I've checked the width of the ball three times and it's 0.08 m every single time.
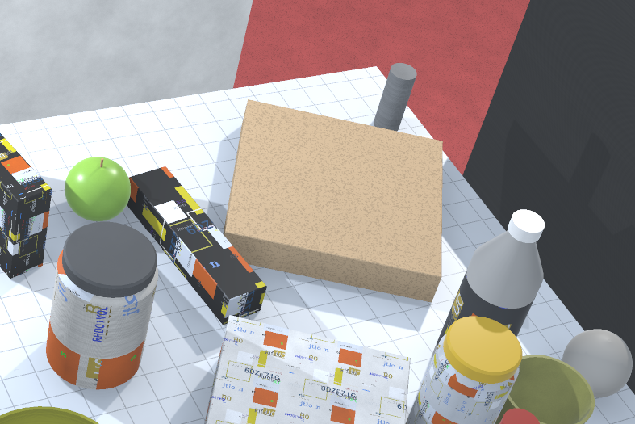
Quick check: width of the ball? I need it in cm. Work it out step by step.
Physical span ≈ 8.0 cm, as given
Answer: 8.0 cm
